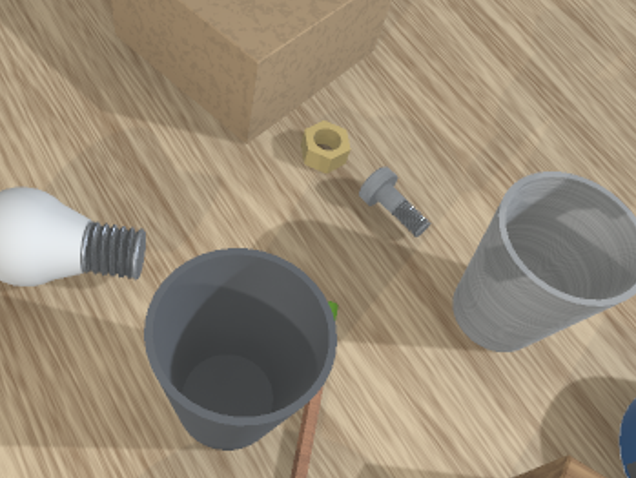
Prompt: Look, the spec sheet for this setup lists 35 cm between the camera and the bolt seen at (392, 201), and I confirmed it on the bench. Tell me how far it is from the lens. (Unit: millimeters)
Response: Depth: 350 mm.

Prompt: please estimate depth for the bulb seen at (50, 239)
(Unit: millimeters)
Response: That's 269 mm.

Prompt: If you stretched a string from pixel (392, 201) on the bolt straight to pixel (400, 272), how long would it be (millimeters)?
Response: It comes to 40 mm.

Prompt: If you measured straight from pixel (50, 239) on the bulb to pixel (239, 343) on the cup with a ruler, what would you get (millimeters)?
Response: I get 98 mm.

